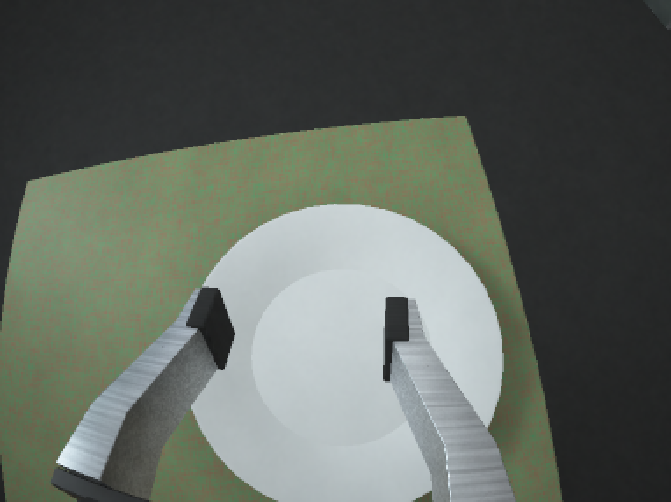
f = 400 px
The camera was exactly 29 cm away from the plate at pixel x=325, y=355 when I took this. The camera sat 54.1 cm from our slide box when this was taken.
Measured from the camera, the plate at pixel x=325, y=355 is 29 cm away.
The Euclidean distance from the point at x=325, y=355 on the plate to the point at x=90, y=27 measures 209.4 cm.
